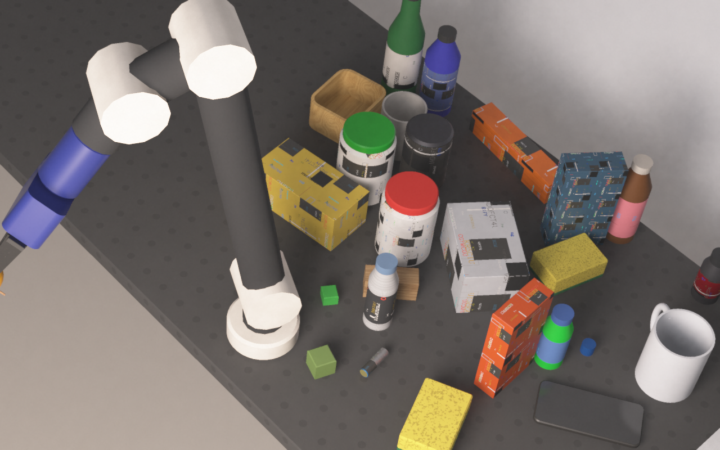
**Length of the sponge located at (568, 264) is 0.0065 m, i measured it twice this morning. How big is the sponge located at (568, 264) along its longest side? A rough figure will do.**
It looks closer to 0.1 m, so I'd double-check that 0.0065 m.

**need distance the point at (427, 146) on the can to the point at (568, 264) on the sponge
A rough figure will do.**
0.3 m.

